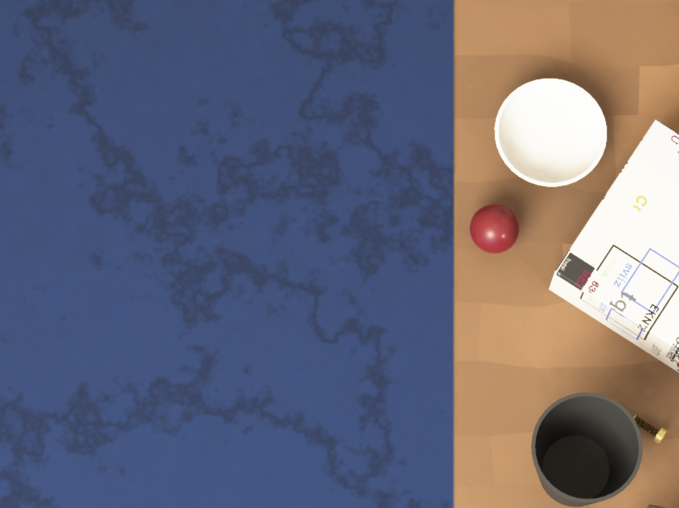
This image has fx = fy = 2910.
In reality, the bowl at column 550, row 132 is 0.09 m wide.
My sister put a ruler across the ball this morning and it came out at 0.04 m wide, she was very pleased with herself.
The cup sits 2.32 m from the camera.
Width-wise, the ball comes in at 0.04 m.
